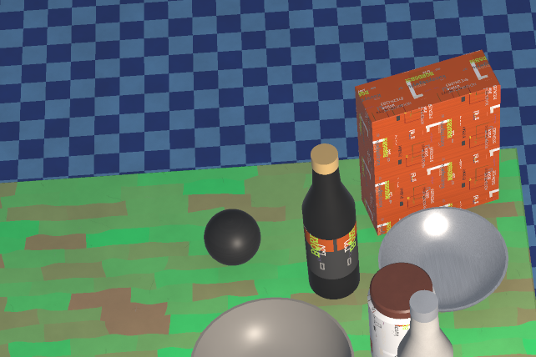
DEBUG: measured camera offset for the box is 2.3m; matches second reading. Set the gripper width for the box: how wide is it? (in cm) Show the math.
Distance = 230.0 cm (given)
Opposite edges: (359, 162), (499, 122)
Size in pixels = √((499 − 359)² + (162 − 122)²) = 146 px
Focal length ≈ 2300 px
Physical size = distance × size in pixels / focal length = 230.0 × 146 / 2300 = 14.6 cm
